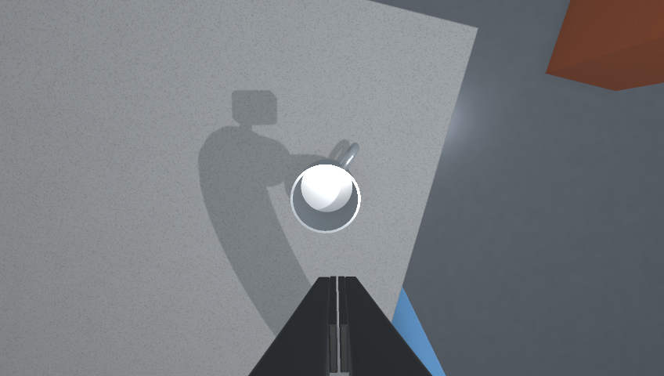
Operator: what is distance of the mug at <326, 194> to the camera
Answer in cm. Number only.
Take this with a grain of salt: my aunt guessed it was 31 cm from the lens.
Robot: 42.5
